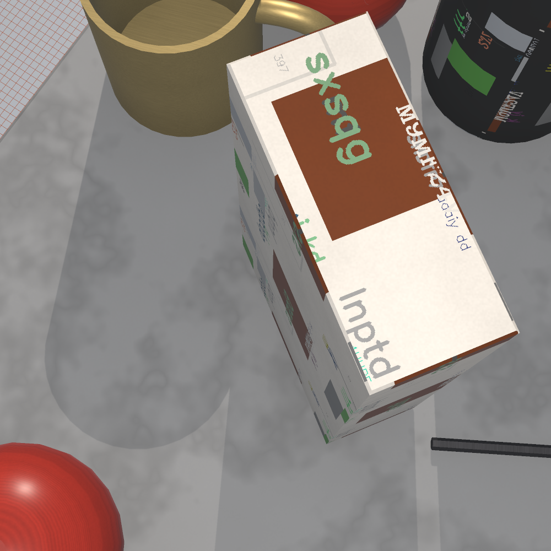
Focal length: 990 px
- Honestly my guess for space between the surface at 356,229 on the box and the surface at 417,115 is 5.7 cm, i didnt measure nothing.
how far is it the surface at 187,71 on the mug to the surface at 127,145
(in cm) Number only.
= 7.3
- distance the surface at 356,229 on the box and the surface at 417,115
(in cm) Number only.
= 21
